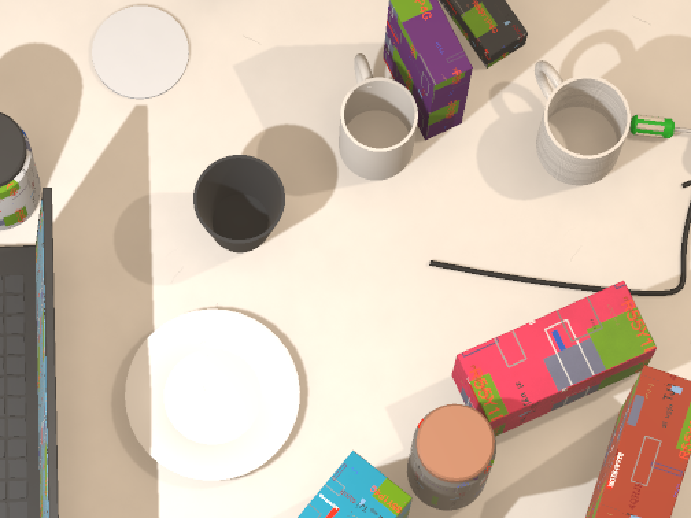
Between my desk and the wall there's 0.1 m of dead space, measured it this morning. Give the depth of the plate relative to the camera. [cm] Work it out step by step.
Physical span ~ 15.7 cm
Endpoints: (151, 455), (273, 333)
Apparent span = sqrt((273 - 151)**2 + (455 - 333)**2) = 173 px
Focal length ~ 3120 px
Distance from the camera = focal length * physical span / apparent span = 3120 * 15.7 / 173 = 283.1 cm
